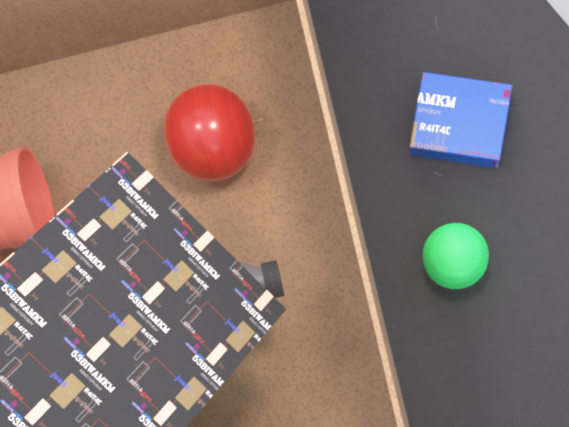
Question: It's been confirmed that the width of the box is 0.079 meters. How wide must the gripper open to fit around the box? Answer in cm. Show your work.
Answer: True size ≈ 7.9 cm (given)
So the width is 7.9 cm.
